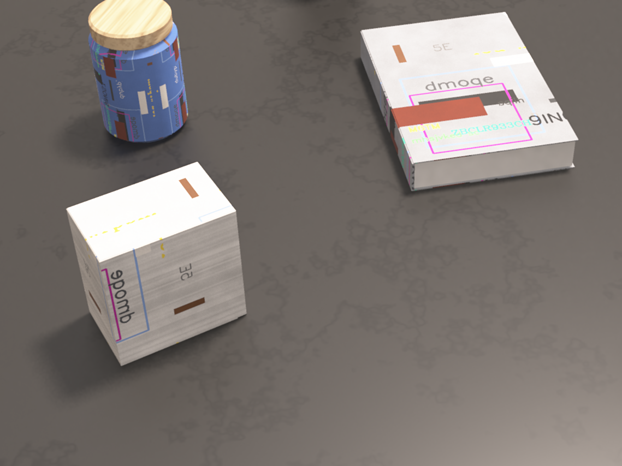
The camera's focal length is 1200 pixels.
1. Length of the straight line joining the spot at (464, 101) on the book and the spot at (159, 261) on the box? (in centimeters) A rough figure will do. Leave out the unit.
33
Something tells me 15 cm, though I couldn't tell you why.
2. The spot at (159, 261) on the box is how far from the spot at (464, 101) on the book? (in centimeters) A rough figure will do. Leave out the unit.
33
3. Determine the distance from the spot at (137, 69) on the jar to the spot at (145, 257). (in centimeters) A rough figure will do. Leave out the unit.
23
